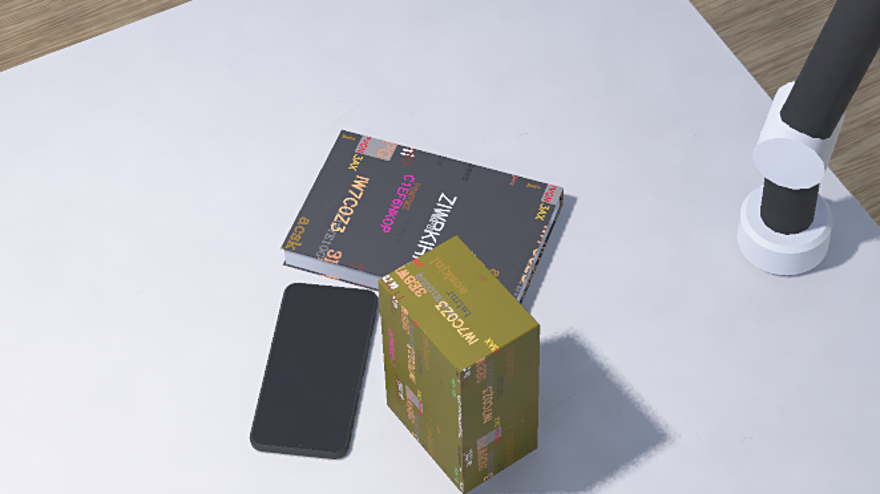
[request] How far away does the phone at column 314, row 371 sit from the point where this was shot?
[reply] 163 cm
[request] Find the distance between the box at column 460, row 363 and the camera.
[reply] 146 cm
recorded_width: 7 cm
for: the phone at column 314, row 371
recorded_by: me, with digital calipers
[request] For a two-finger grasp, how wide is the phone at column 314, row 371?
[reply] 7 cm
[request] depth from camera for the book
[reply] 165 cm
